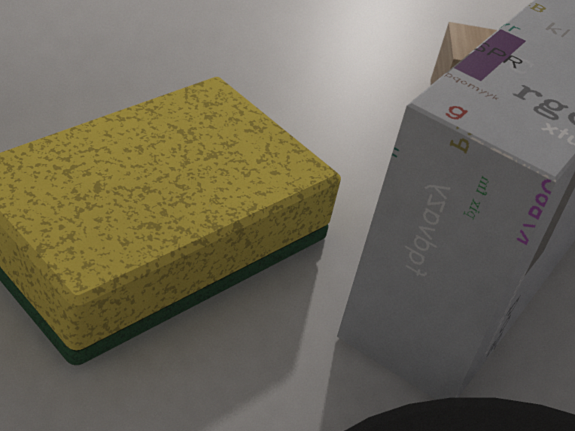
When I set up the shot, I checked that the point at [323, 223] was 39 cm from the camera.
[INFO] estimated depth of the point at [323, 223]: 39 cm
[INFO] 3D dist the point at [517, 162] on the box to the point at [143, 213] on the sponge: 14 cm
